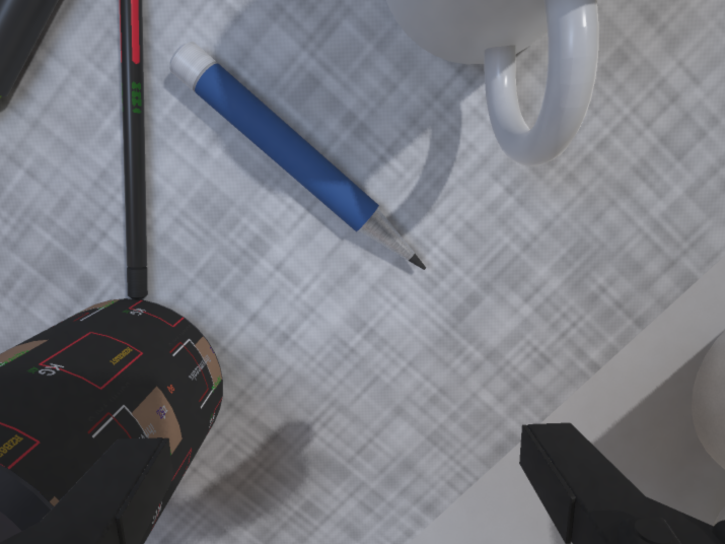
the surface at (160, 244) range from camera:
198 mm
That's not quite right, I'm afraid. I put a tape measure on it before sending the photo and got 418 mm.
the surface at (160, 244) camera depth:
418 mm
